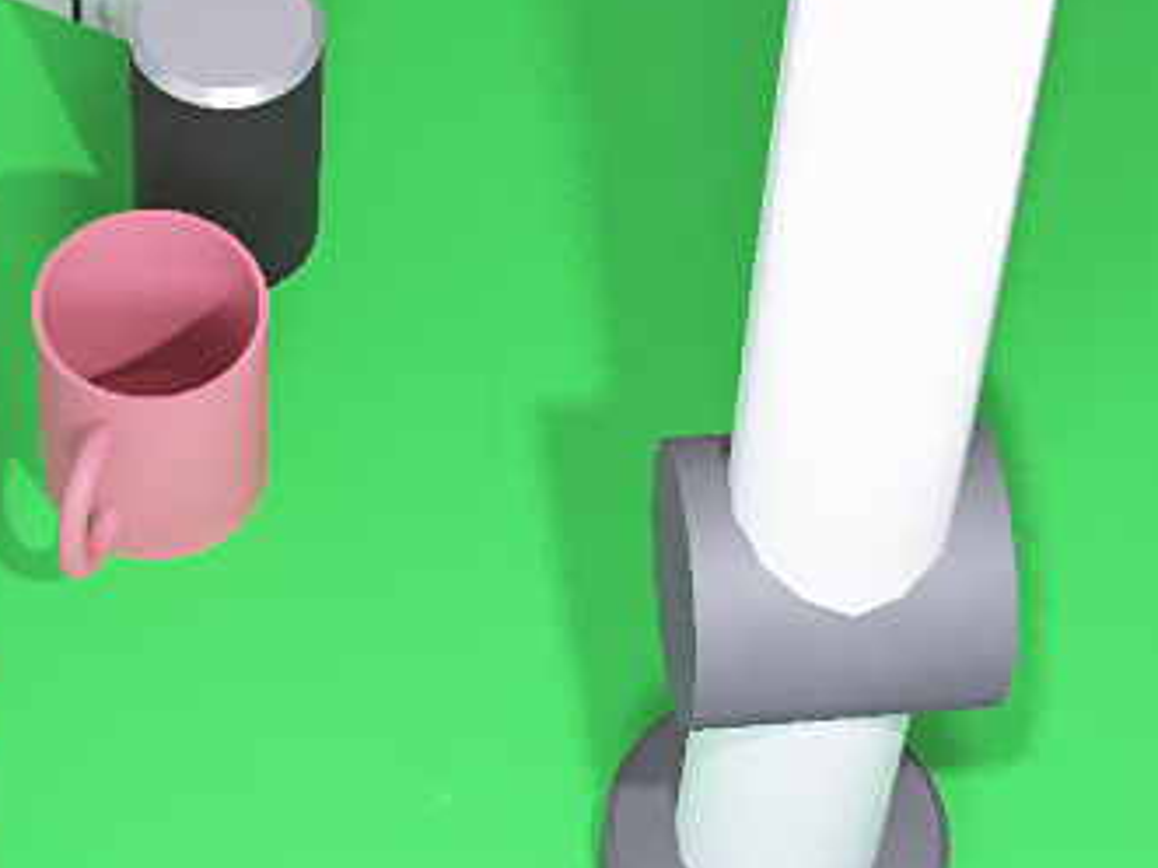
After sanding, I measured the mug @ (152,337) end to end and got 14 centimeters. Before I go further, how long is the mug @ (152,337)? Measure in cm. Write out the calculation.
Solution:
Actual span: about 14.0 cm (your figure)
No estimate is needed, so the answer is 14.0 cm.
